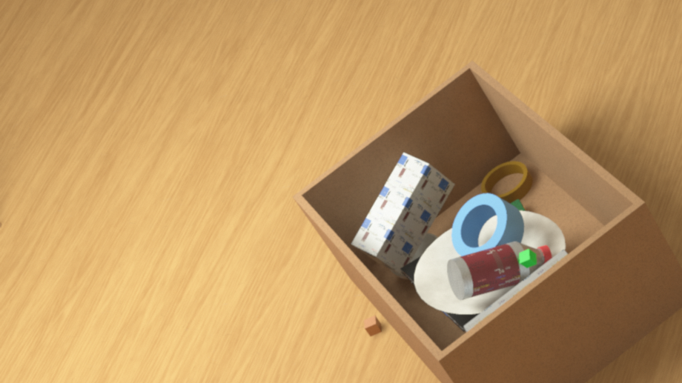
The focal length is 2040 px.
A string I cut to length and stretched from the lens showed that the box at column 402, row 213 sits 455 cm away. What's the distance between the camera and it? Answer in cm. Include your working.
Depth = 455.0 cm (as stated)
So the depth is 455.0 cm.
